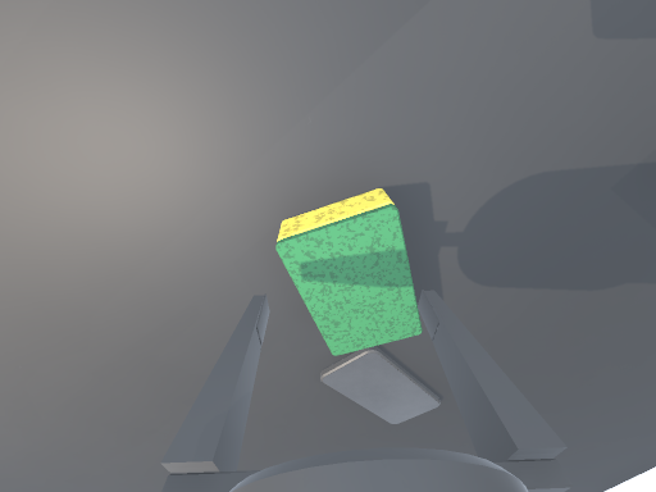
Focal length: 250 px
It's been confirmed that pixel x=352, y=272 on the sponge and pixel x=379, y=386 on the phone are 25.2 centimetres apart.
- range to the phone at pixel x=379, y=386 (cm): 36.8
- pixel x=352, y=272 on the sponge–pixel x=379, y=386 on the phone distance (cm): 25.2
